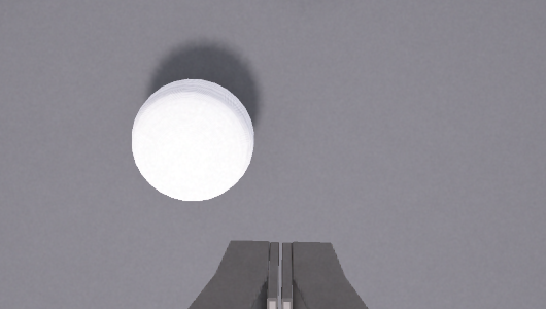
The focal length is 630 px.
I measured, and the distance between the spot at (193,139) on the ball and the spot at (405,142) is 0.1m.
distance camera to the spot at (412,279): 0.3m
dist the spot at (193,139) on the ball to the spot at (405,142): 0.1m
